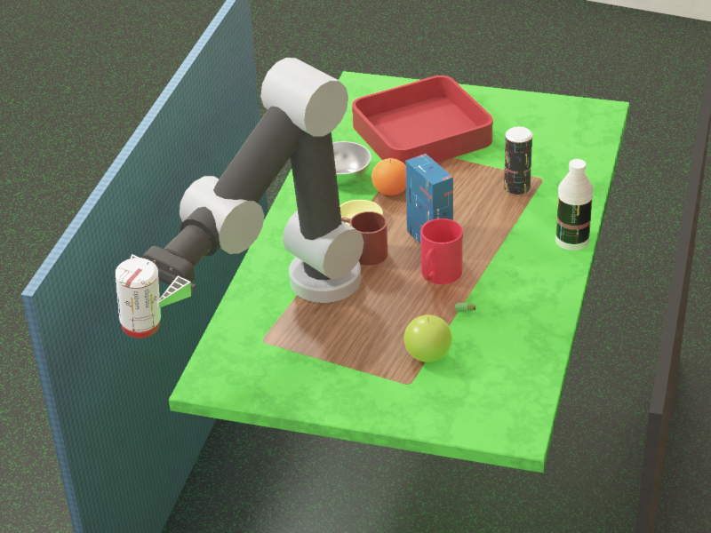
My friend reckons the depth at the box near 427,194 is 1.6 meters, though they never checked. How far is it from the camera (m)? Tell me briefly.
2.78 meters from the camera.
